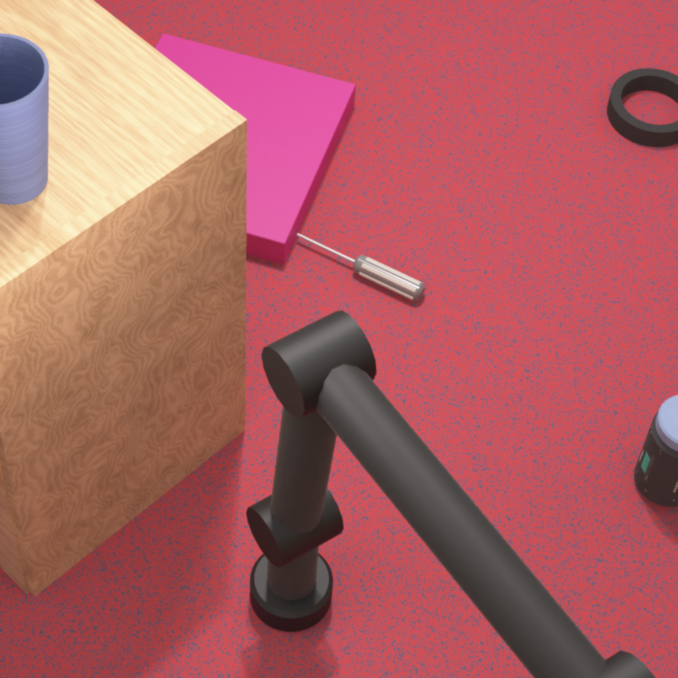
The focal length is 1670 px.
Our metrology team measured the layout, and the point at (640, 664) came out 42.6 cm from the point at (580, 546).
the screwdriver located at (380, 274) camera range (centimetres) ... 149.3
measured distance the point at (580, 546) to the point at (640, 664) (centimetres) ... 42.6
